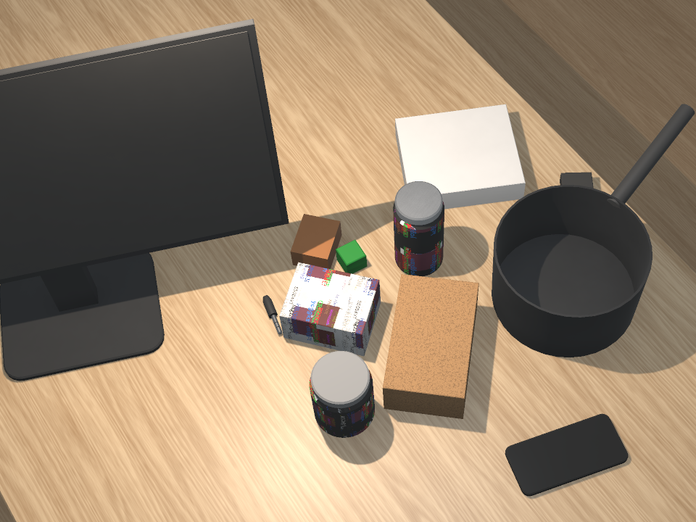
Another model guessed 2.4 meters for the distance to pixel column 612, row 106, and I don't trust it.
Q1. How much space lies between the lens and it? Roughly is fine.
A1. approx. 2.9 meters

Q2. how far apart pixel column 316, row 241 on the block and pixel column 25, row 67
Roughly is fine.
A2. approx. 0.5 meters

